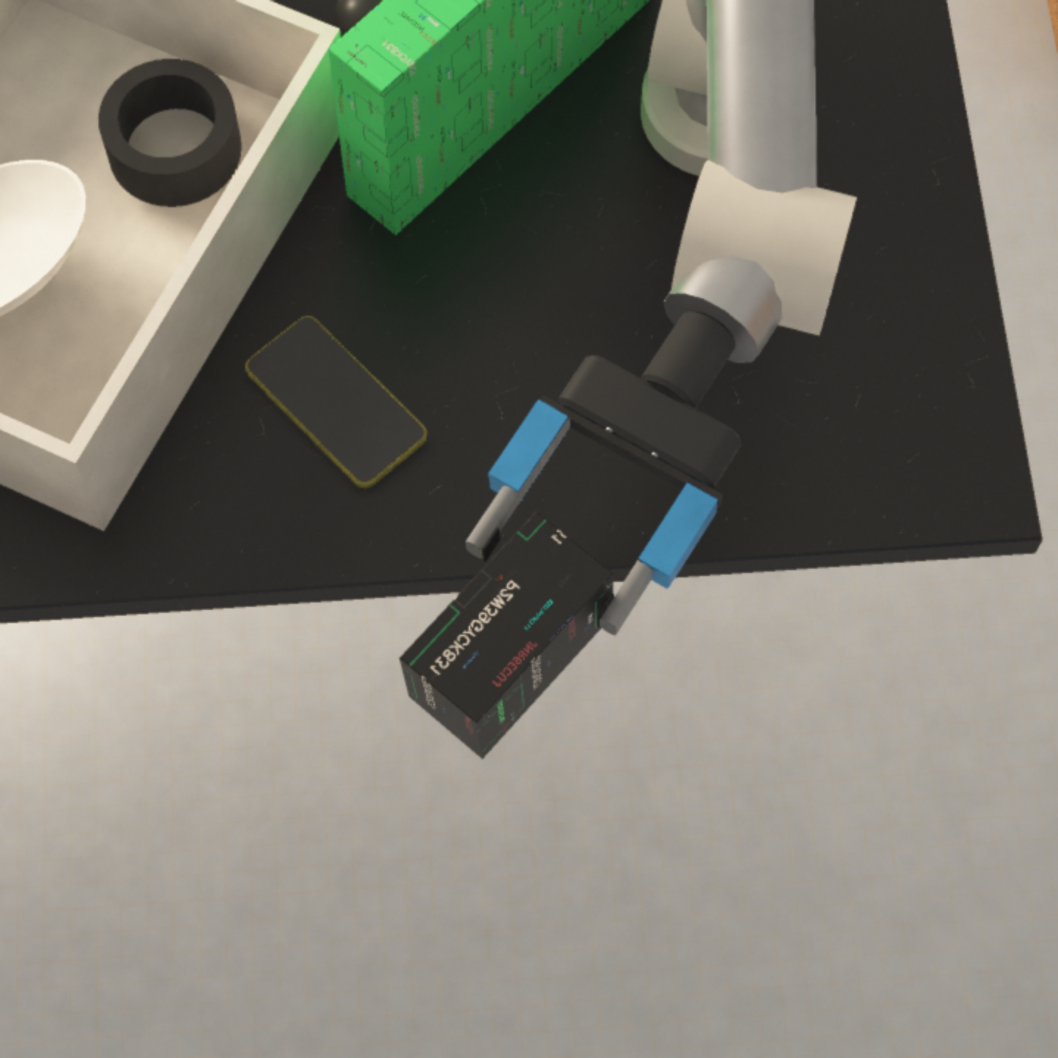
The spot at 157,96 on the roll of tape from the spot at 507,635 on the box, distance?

2 ft.

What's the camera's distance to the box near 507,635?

5 ft.

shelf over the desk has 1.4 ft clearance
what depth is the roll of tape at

6 ft.

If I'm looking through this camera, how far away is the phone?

6 ft.

